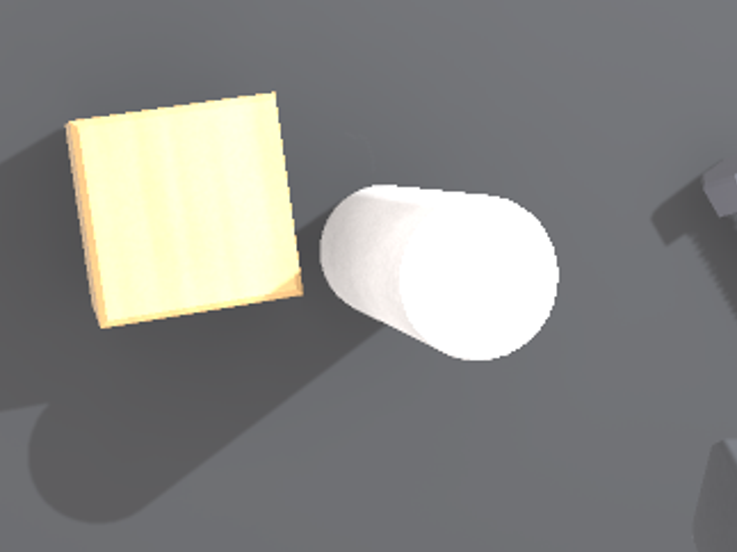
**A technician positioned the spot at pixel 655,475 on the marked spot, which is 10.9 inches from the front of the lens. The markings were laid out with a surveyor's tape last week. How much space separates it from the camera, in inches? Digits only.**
10.9

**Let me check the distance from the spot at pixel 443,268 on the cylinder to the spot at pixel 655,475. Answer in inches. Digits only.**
4

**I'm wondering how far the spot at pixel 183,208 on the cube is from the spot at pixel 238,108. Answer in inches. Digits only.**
0.8

